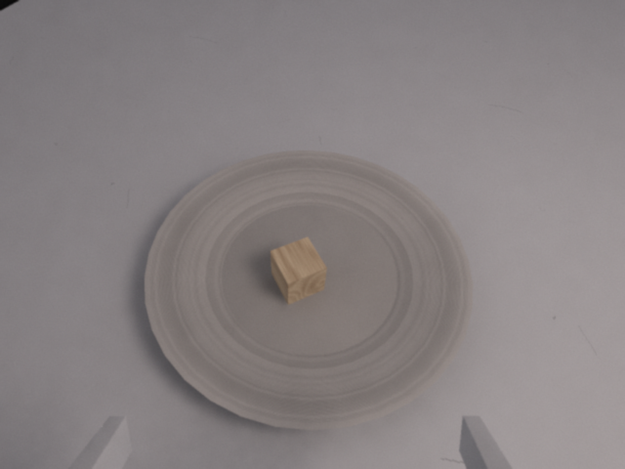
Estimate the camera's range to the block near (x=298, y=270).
9.5 inches.
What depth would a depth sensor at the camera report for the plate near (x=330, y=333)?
9.7 inches.
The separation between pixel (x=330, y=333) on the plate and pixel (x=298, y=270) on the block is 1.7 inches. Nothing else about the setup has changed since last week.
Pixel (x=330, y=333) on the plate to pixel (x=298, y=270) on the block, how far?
1.7 inches.
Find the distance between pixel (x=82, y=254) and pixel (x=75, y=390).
3.7 inches.
